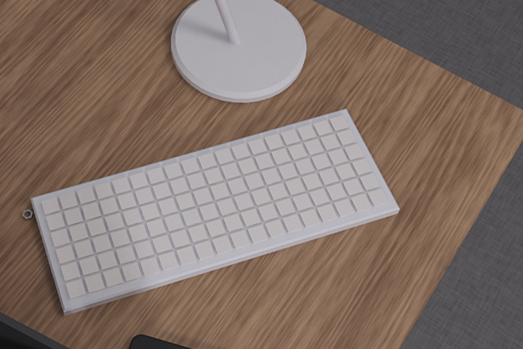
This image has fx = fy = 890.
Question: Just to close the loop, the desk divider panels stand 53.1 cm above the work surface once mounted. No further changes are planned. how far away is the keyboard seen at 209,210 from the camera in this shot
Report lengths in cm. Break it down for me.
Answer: Actual size ≈ 35.6 cm
Edge pixels: (47, 257), (371, 157)
Apparent size = √((371 − 47)² + (257 − 157)²) = 339 px
Depth = focal length × actual size / apparent size = 890 × 35.6 / 339 = 93.5 cm
